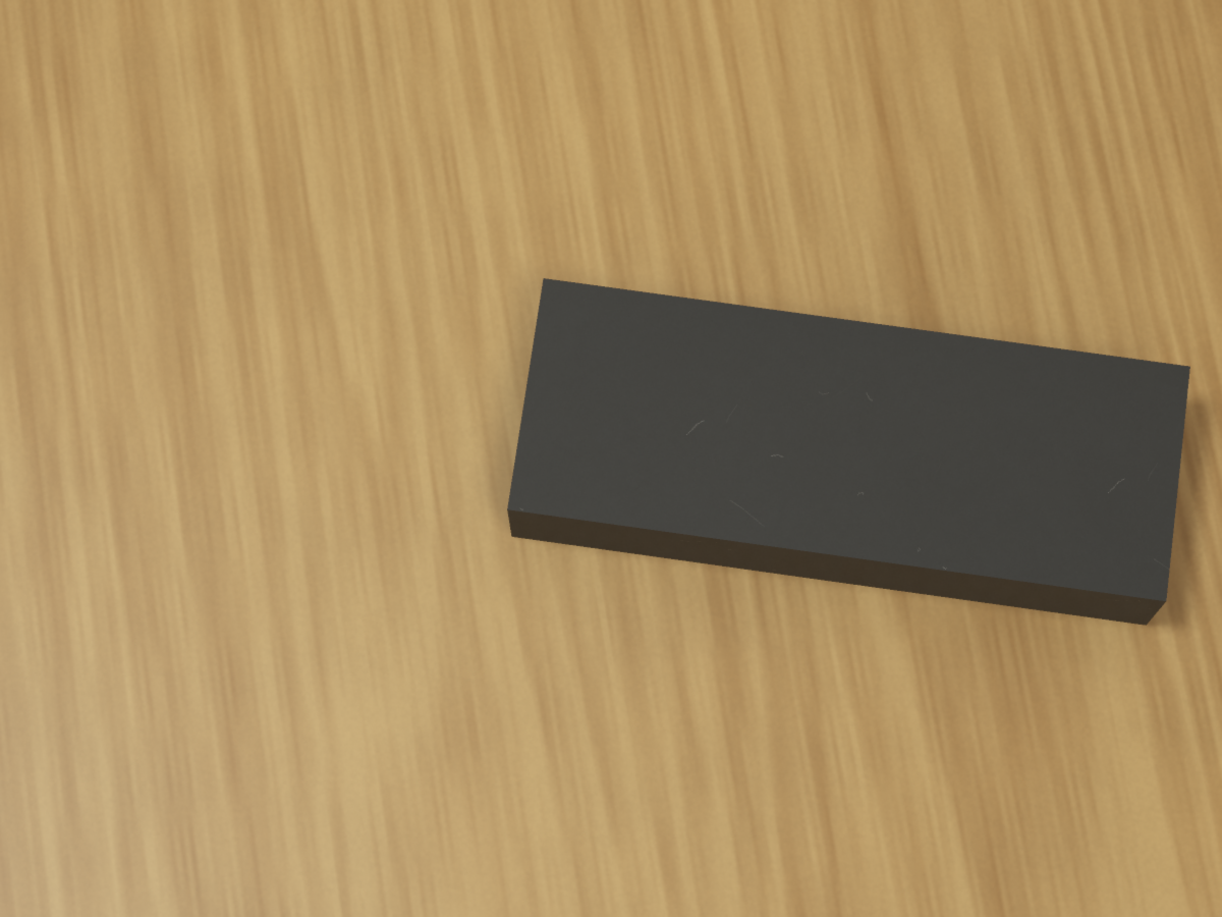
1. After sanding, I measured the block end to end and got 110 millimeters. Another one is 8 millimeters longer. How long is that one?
That would be 118 millimeters.
